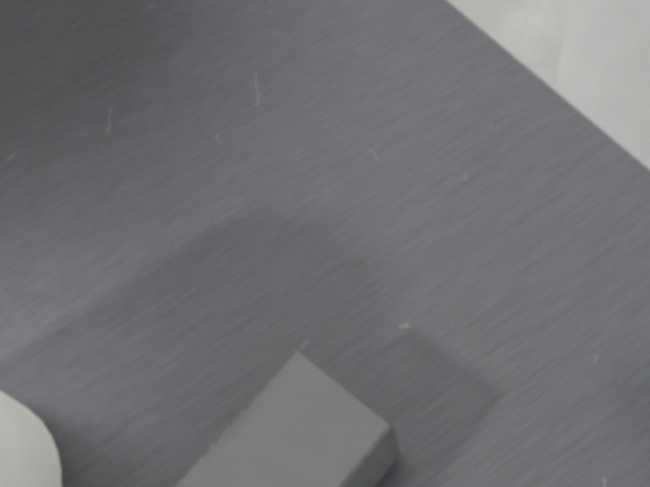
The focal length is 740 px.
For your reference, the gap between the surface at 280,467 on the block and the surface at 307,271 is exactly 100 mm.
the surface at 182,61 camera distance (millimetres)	400
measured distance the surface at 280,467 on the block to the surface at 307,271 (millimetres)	100
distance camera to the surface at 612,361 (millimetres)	281
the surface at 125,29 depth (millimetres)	420
